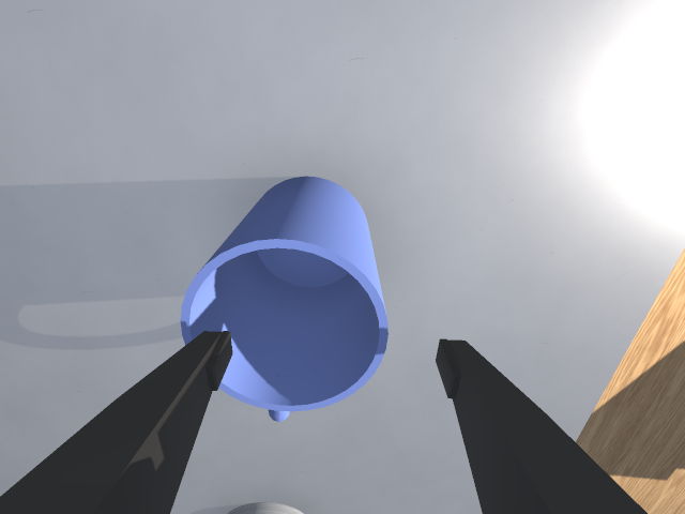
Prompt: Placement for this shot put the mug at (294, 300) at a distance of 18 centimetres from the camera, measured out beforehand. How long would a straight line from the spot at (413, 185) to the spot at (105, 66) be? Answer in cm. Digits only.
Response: 14.8

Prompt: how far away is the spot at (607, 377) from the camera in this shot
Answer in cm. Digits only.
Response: 22.4

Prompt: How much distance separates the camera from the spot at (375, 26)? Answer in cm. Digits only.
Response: 14.9

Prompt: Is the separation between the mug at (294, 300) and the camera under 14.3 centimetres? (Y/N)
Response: N

